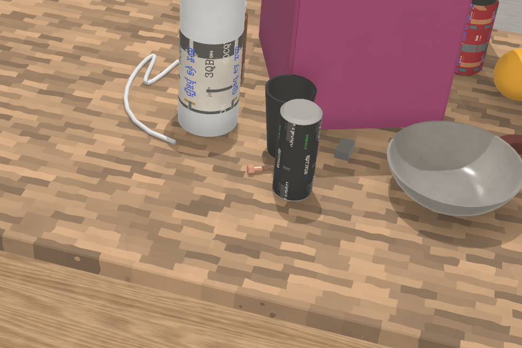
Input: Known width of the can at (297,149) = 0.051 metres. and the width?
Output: The span of the can at (297,149) from edge to edge is 0.051 metres.
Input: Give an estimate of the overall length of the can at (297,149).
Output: The span of the can at (297,149) along its longest direction is 0.137 metres.
